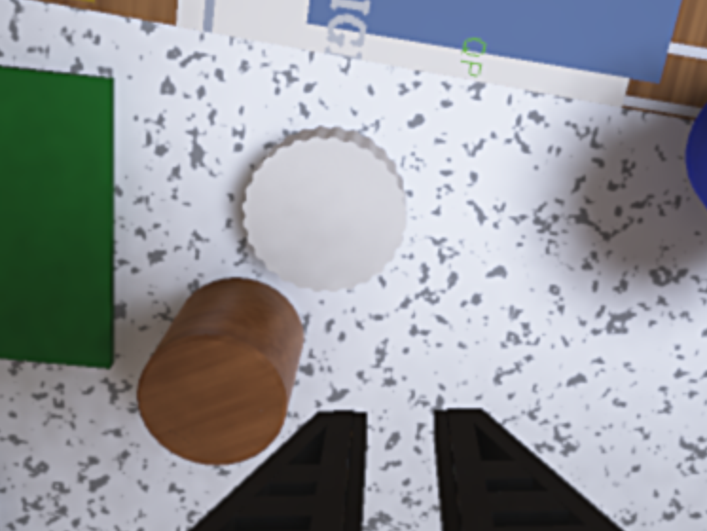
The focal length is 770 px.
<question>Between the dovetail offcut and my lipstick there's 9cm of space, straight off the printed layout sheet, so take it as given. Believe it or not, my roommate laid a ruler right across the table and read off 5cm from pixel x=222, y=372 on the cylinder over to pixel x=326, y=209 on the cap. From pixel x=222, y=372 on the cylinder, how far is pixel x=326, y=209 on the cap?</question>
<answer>5cm</answer>
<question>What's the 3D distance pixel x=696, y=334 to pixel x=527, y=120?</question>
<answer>roughly 9cm</answer>
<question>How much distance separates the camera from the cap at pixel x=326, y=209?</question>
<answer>roughly 21cm</answer>
